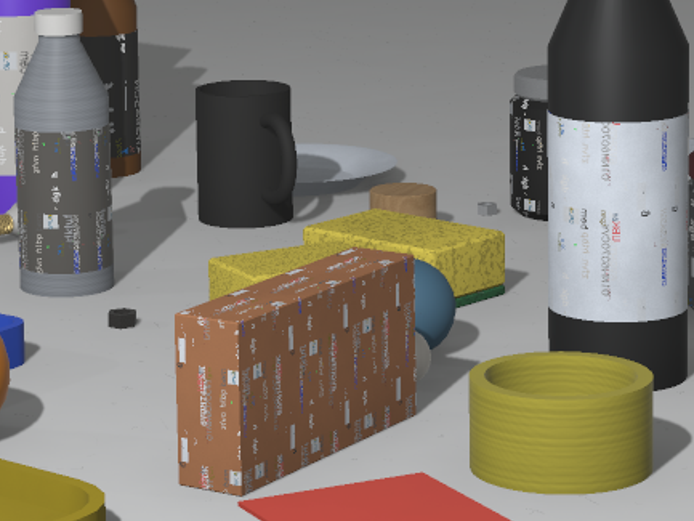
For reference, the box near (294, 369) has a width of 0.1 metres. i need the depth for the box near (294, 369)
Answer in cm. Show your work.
True size = 10.0 cm, as given
Opposite edges: (263, 280), (329, 454)
Size in pixels = √((329 - 263)² + (454 - 280)²) = 186 px
Focal length ≈ 3100 px
Depth = focal length × true size / size in pixels = 3100 × 10.0 / 186 = 166.7 cm
